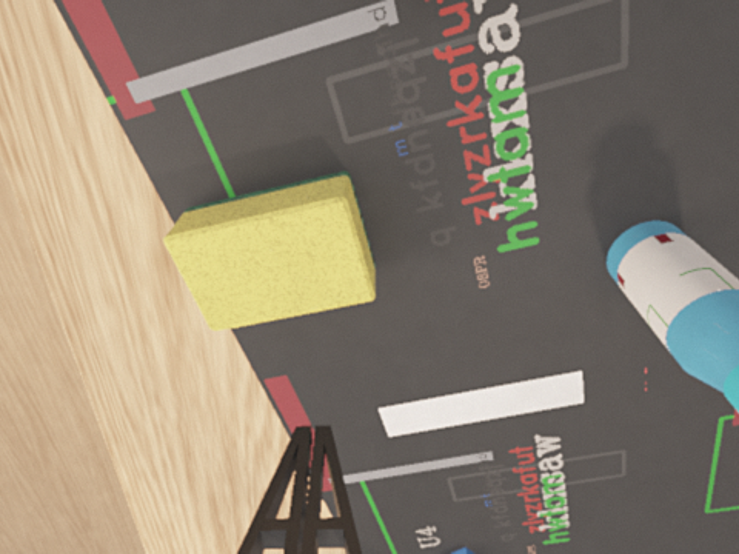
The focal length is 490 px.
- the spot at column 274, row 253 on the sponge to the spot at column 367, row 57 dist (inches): 4.1
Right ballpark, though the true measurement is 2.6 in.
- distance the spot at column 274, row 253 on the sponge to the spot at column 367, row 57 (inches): 2.6
